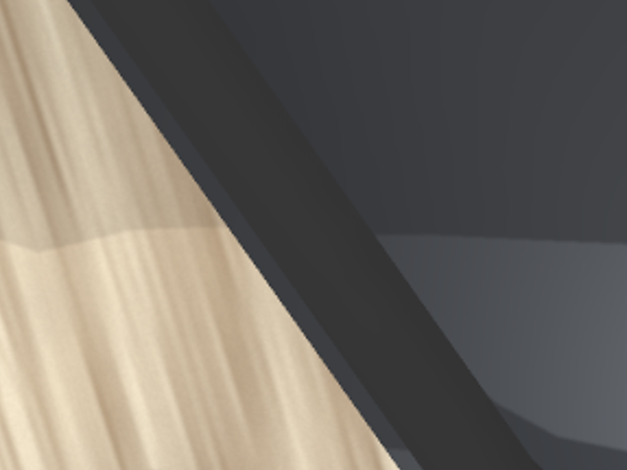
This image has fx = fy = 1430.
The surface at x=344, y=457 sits 273 mm from the camera.
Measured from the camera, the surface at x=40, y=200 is 278 mm away.
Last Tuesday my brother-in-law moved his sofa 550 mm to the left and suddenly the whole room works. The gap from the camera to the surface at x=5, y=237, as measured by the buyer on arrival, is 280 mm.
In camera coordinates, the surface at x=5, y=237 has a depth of 280 mm.
